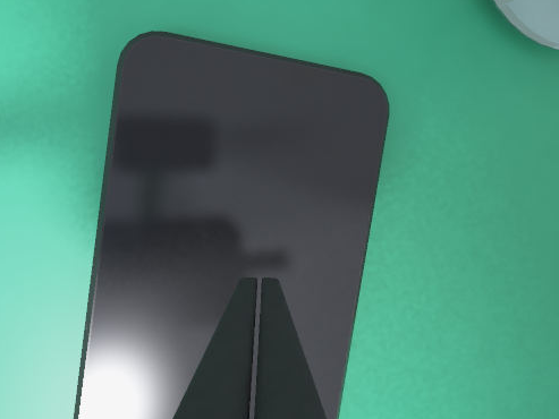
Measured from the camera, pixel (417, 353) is 0.15 m away.
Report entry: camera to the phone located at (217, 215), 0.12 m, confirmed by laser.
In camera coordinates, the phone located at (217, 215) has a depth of 0.12 m.
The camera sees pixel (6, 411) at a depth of 0.12 m.
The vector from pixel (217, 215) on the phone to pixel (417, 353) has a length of 0.08 m.
